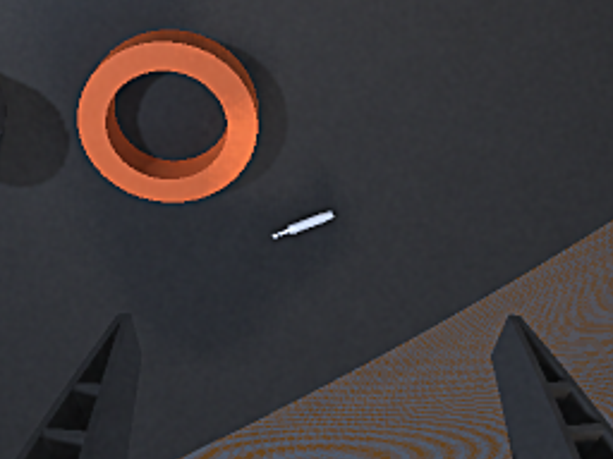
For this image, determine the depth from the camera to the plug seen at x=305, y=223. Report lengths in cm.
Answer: 40.1
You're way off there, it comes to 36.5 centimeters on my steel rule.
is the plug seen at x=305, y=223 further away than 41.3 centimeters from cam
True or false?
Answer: false
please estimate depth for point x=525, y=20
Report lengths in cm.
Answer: 28.9
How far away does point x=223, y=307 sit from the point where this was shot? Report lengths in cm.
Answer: 41.6
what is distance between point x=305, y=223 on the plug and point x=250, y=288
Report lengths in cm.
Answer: 7.4
